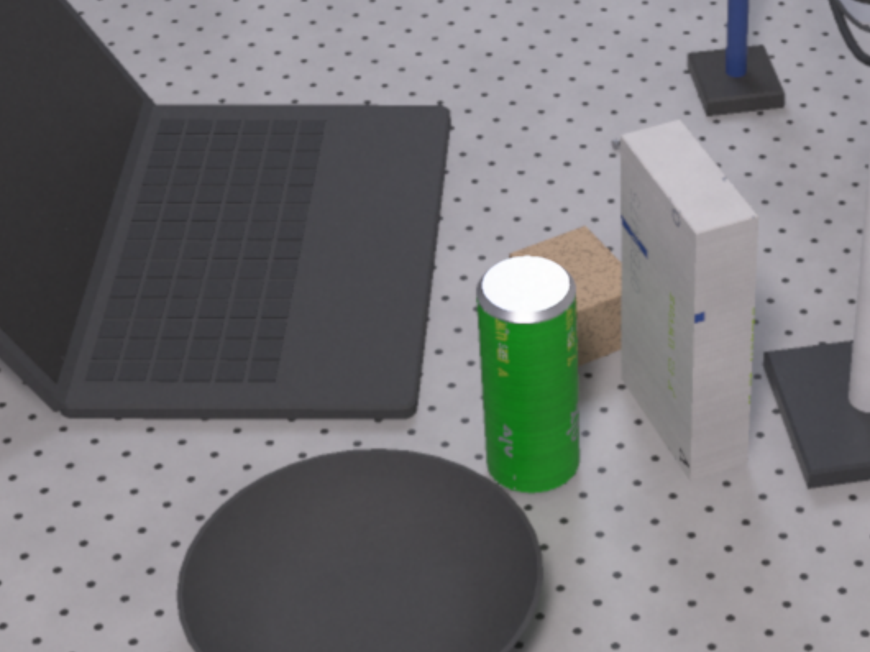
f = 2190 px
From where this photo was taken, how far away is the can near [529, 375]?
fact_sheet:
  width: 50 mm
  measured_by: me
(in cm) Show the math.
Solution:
Real size ~ 5.0 cm (as stated)
Edges: (481, 378), (576, 373)
Size in pixels = sqrt((576 - 481)**2 + (378 - 373)**2) = 95 px
Distance = focal length * real size / size in pixels = 2190 * 5.0 / 95 = 115.3 cm
